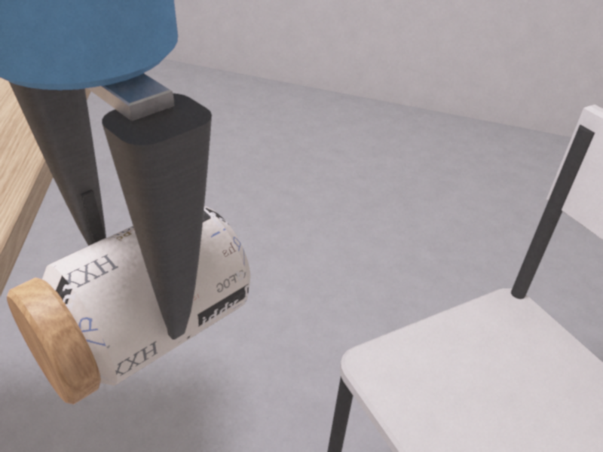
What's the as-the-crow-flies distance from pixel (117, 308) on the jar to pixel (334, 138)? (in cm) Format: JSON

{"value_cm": 225.9}

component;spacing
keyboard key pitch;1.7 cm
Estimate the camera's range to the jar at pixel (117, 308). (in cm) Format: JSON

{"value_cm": 23.8}

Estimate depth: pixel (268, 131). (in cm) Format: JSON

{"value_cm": 246.3}

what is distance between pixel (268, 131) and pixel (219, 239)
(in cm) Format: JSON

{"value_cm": 223.5}

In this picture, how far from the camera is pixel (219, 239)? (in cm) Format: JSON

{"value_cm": 26.8}

